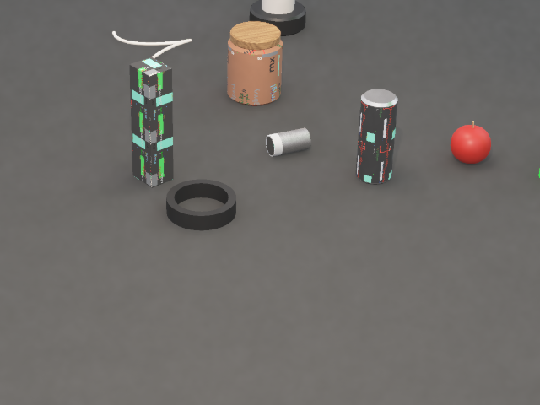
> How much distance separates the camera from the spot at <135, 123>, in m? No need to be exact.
Somewhere near 1.9 m.
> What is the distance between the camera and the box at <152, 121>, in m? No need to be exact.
It's 1.9 m away.
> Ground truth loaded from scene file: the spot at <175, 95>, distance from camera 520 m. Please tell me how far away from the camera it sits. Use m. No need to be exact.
Roughly 2.2 m. The 520 m figure must have the wrong number or unit.
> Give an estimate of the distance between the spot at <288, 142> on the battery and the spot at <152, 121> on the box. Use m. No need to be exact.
It comes to 0.2 m.
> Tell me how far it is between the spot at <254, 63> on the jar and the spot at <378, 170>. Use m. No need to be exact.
Estimated: 0.3 m.
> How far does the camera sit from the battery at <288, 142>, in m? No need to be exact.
Roughly 2 m from the viewpoint.
